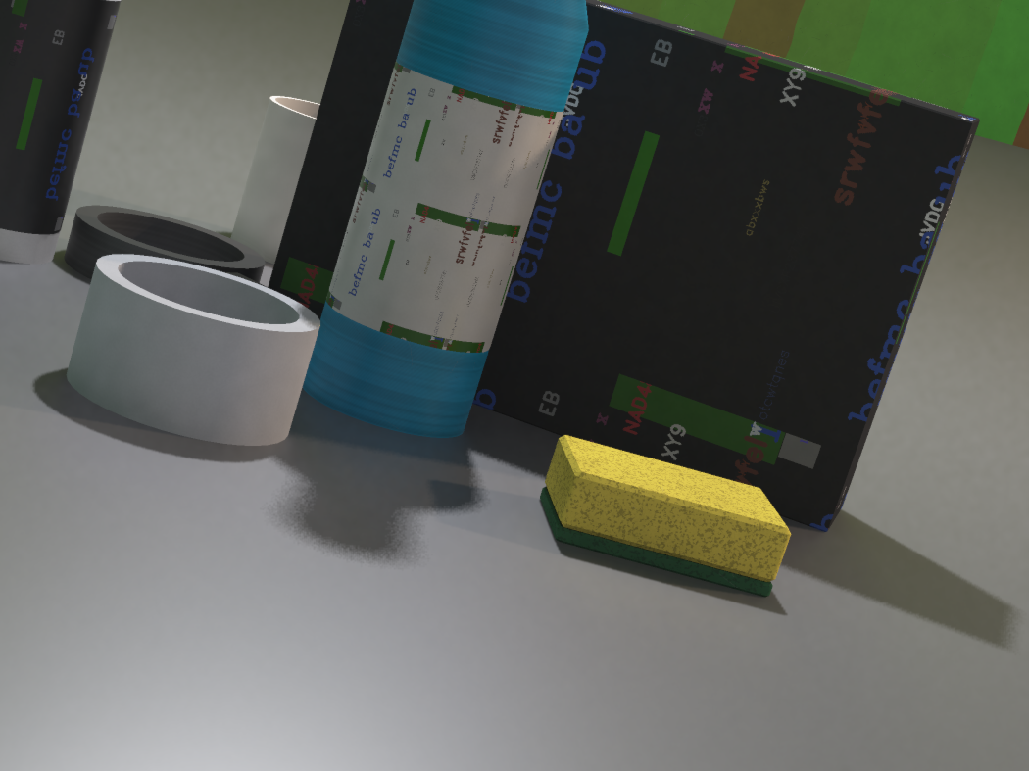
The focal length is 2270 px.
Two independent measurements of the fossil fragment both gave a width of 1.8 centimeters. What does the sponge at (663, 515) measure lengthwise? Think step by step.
Distance ≈ 90.4 cm
Edges: (546, 483), (785, 549)
Span in the image = √((785 - 546)² + (549 - 483)²) = 248 px
True span = distance · span in the image / focal length = 90.4 · 248 / 2270 = 9.9 cm
